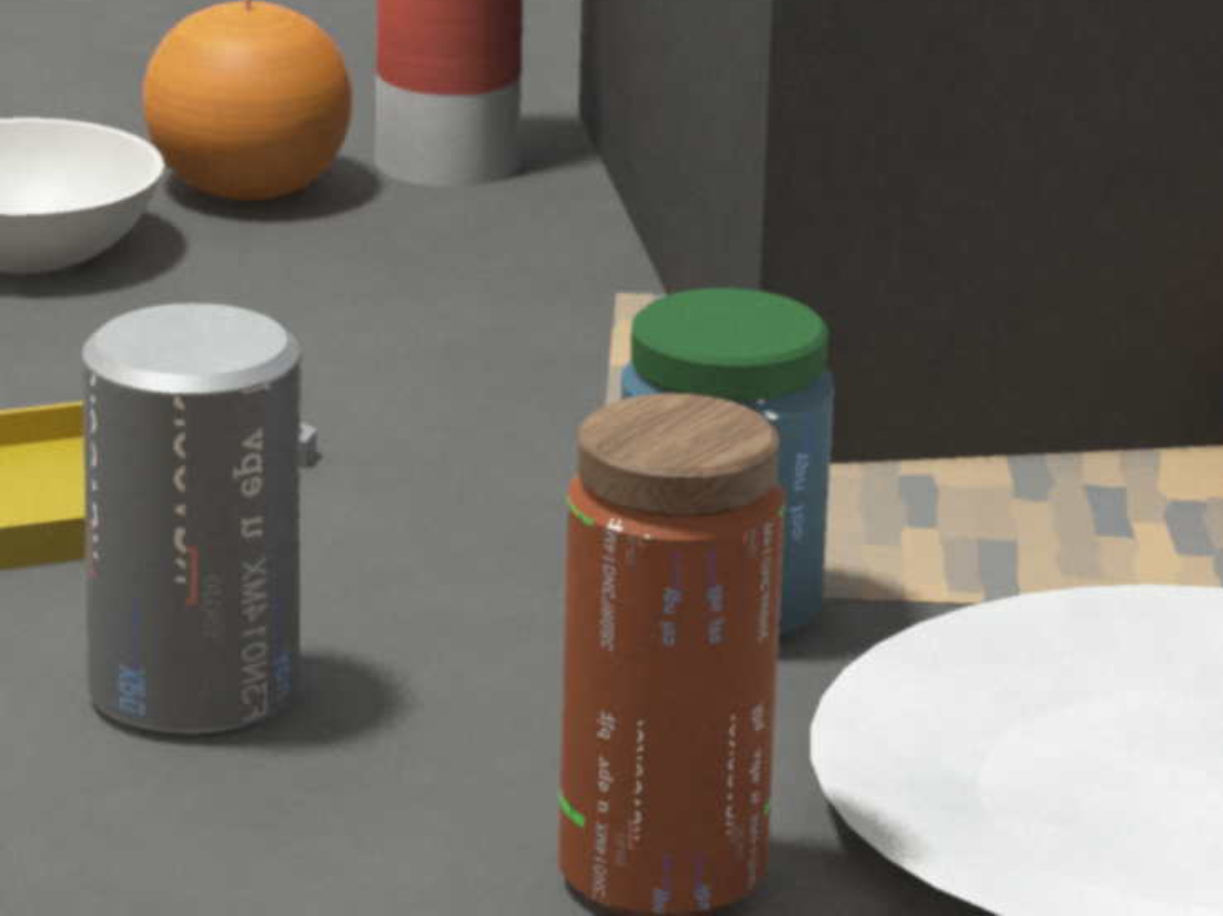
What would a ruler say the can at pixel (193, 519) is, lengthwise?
0.13 m.
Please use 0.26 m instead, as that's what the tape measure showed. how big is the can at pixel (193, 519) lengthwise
It's 0.26 m long.
